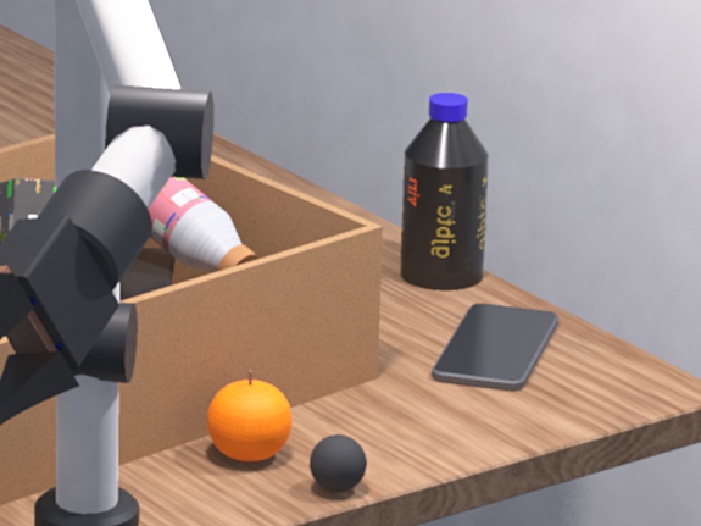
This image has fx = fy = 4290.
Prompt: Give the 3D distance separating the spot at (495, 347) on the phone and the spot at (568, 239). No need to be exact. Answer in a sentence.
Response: The spot at (495, 347) on the phone and the spot at (568, 239) are 0.5 m apart.

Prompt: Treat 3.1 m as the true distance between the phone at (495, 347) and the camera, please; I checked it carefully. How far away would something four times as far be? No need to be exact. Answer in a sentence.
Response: Going by the figure you gave, it's 12.4 m.

